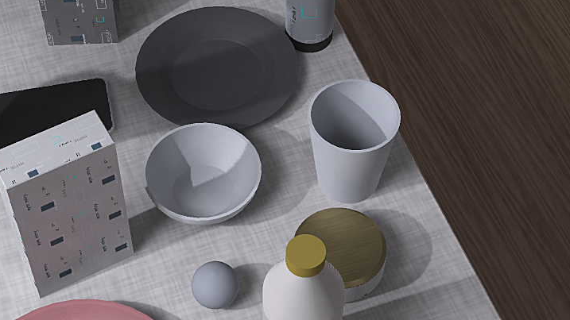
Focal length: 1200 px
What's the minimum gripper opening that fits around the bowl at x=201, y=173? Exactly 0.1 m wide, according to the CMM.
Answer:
0.1 m wide.
